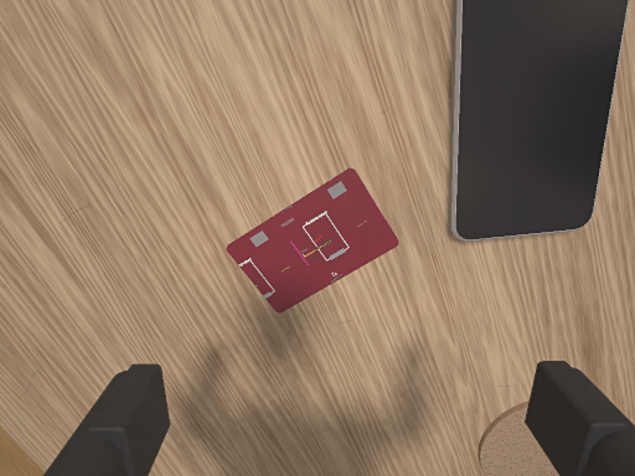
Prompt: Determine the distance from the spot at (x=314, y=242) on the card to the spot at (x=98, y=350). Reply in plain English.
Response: They're about 0.157 metres apart.

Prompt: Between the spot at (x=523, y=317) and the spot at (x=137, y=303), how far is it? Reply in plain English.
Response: Somewhere around 0.24 metres.

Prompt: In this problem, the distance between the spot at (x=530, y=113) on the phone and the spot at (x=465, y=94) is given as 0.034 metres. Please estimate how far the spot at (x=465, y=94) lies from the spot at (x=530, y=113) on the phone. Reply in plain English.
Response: It comes to 0.034 metres.

